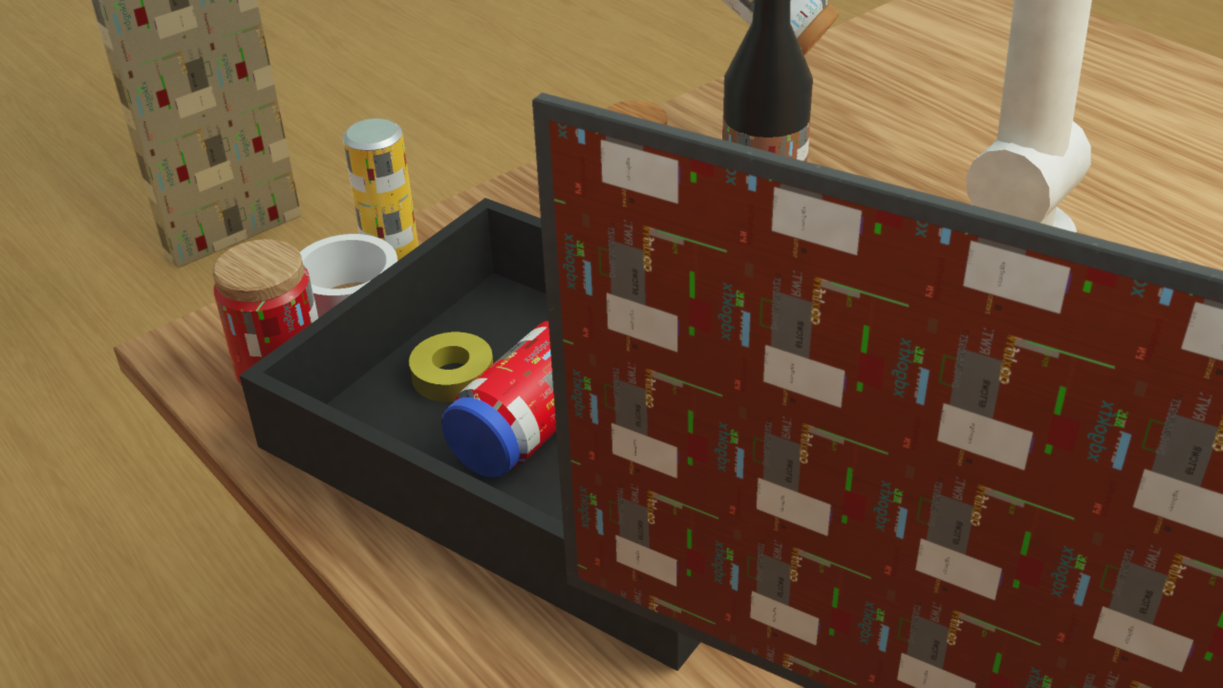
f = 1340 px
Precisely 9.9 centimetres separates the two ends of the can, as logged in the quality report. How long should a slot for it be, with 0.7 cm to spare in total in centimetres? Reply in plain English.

Going by the figure you gave, it's 10.6 cm.

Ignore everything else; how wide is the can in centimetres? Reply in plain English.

4.4 cm wide.

